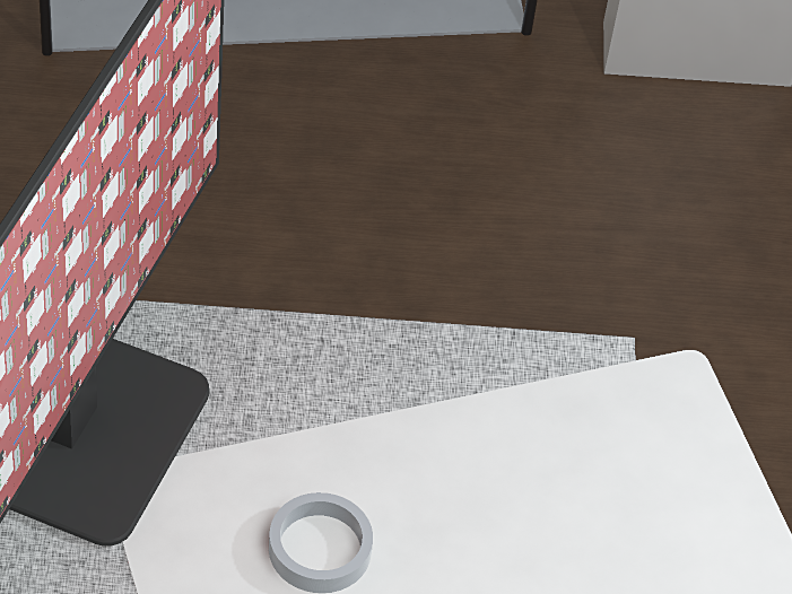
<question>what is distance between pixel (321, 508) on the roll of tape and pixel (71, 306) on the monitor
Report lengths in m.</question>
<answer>0.3 m</answer>
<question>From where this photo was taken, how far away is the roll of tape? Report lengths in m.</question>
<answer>2.3 m</answer>
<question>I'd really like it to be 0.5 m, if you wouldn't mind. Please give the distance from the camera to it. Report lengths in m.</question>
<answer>2.3 m</answer>
